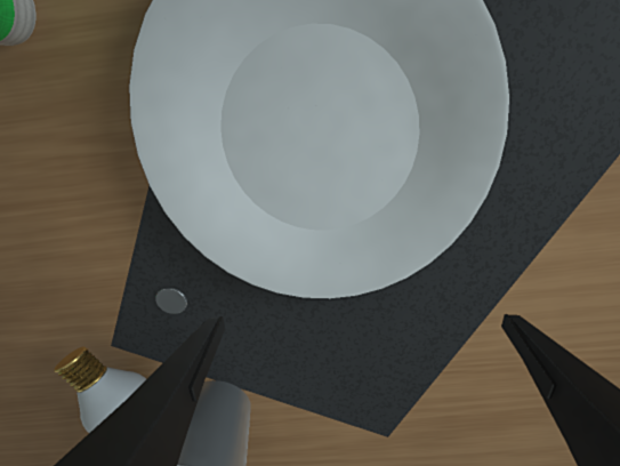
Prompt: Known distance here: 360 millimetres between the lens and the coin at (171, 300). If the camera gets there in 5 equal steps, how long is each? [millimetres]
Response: 72 millimetres

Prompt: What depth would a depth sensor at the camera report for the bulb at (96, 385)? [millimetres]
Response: 356 millimetres

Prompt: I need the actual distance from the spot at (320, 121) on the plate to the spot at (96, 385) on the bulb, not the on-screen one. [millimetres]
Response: 331 millimetres

